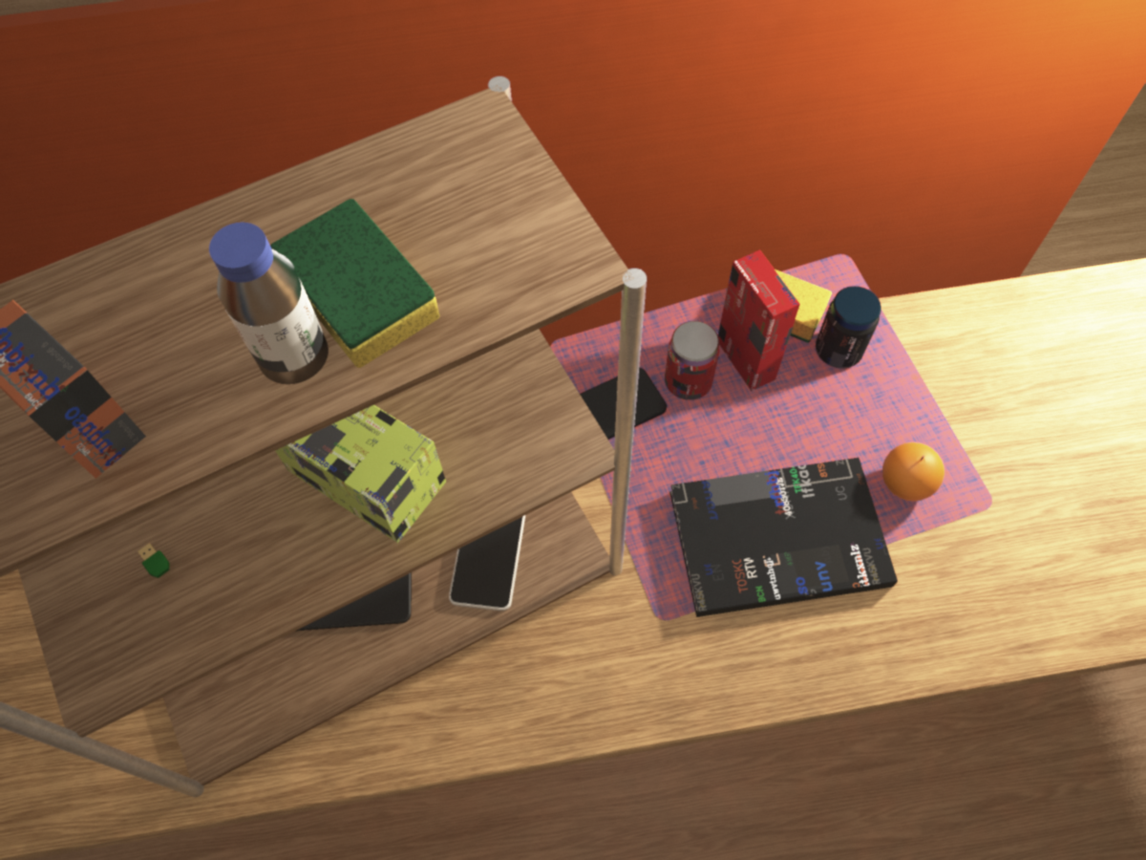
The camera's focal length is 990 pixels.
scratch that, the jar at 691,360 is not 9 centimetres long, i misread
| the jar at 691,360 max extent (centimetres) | 10 |
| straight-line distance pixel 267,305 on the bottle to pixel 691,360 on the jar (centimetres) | 69.3 |
